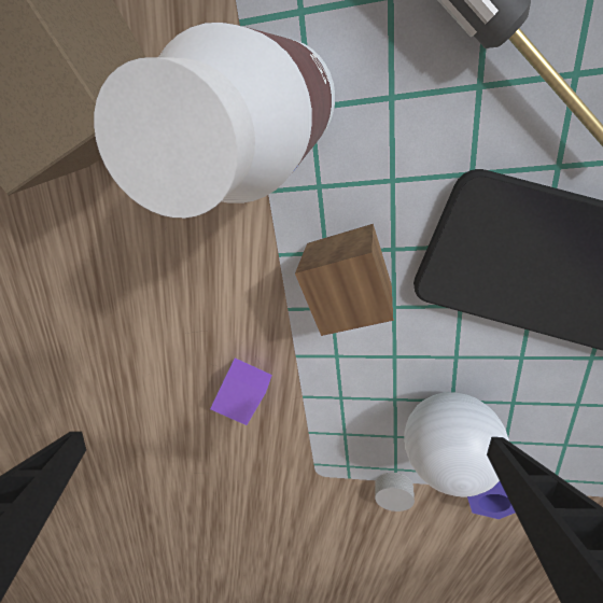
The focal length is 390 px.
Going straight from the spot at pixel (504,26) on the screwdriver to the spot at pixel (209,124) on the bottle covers 124 millimetres.
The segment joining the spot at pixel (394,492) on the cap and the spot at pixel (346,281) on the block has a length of 189 millimetres.
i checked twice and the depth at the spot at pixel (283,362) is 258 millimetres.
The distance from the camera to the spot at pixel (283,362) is 258 millimetres.
